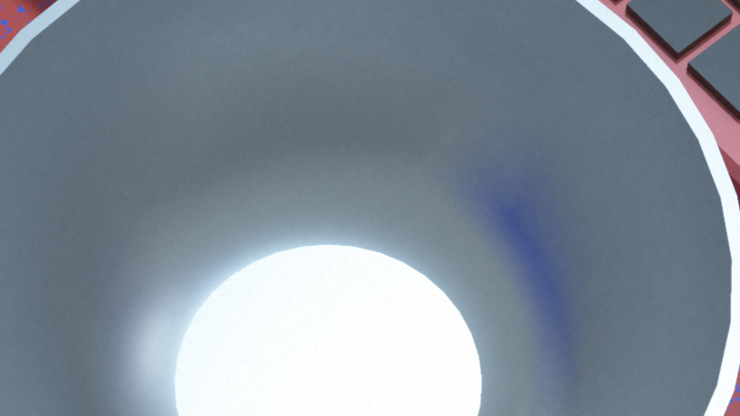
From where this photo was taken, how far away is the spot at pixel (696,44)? The depth is 21.9 inches.
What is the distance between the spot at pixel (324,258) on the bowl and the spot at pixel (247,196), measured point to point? About 0.8 inches, straight-line.
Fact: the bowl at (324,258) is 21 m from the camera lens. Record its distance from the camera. 21 m can't be right. It looks like about 21.4 inches.
